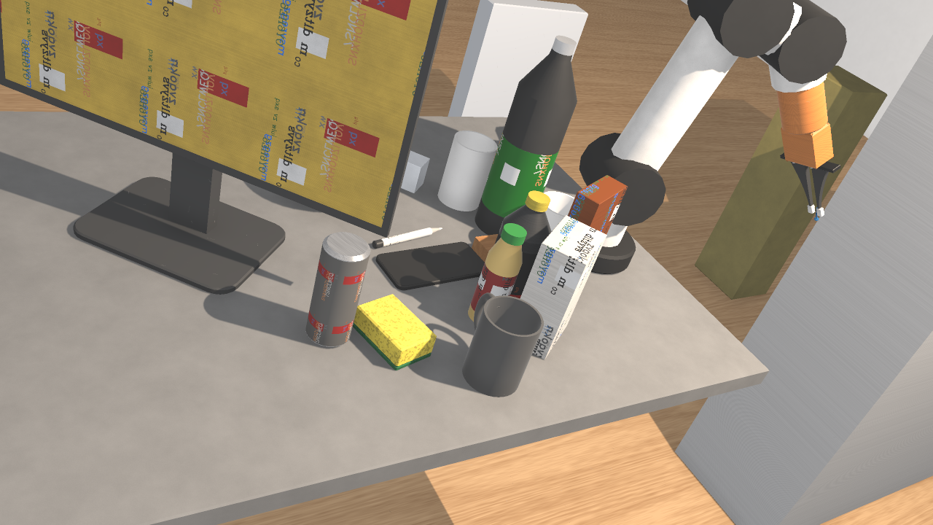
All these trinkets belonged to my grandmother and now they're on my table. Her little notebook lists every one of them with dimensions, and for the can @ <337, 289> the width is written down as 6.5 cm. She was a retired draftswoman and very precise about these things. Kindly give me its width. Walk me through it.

Real size: about 6.5 cm (as stated)
So the width is 6.5 cm.
